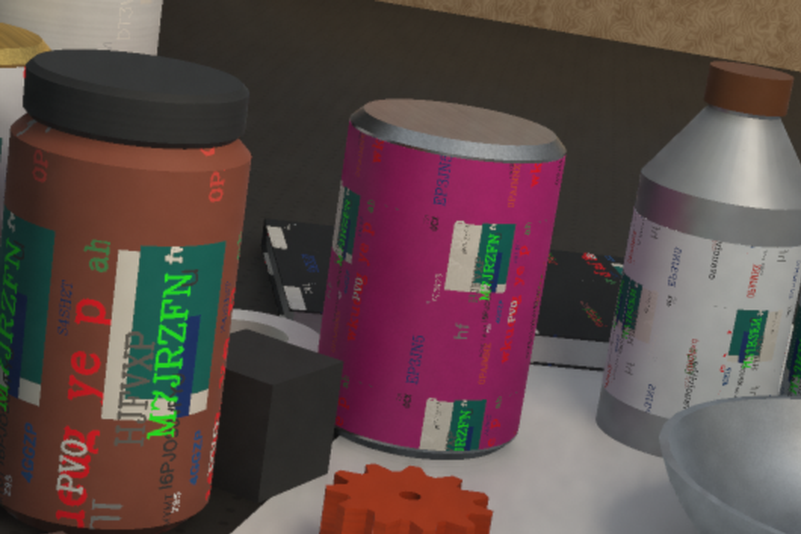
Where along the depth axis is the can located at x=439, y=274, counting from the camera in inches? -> About 25 inches
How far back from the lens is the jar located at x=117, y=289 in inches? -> About 20.8 inches
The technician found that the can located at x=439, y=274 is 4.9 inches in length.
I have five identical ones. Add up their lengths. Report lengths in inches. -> 24.5 inches
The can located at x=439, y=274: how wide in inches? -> About 2.8 inches
